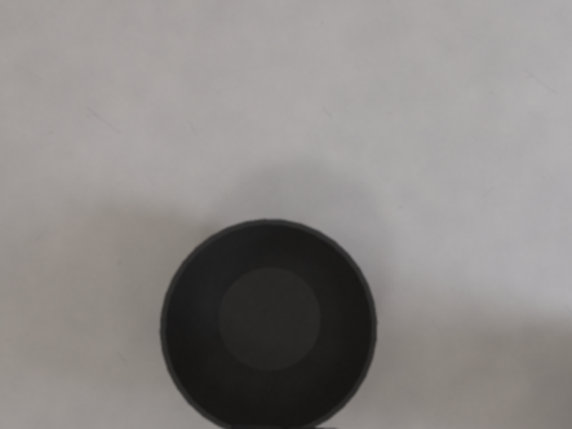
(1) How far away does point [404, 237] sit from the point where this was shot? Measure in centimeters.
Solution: 34.5 centimeters
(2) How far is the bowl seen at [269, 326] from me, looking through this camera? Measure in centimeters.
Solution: 33.5 centimeters
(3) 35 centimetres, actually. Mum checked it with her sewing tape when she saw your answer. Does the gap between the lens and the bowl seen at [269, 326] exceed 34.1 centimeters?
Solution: yes
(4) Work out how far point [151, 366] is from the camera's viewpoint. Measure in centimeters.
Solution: 35.1 centimeters
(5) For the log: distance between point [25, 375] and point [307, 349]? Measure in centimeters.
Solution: 17.7 centimeters
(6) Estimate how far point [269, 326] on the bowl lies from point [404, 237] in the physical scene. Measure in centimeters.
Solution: 10.4 centimeters
